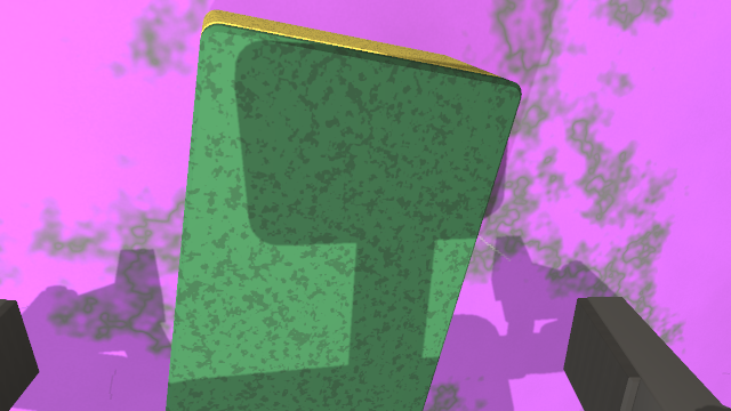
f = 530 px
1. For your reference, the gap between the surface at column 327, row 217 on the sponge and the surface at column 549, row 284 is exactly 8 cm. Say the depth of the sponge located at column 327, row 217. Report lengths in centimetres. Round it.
8 cm.
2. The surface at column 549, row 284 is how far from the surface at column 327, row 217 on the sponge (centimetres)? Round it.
8 cm.
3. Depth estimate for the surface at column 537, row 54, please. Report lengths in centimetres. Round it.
11 cm.
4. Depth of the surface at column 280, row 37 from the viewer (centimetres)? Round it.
7 cm.
